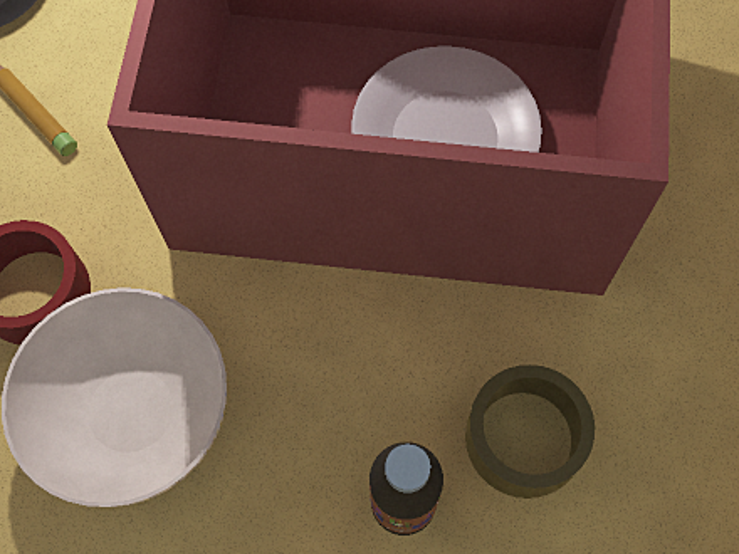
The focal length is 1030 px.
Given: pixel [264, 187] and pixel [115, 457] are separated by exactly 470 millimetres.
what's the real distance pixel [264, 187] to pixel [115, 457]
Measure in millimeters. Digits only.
470
